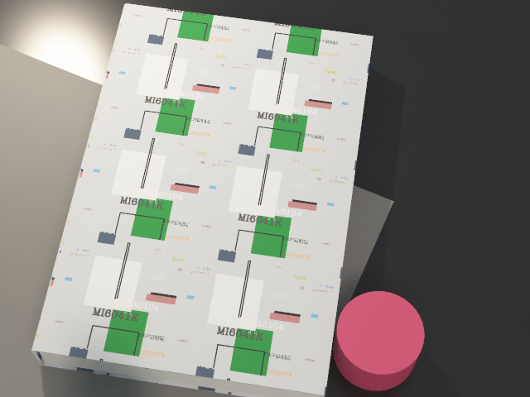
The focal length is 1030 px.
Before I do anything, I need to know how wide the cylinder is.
0.048 meters
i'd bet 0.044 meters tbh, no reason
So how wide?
0.048 meters
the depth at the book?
0.625 meters
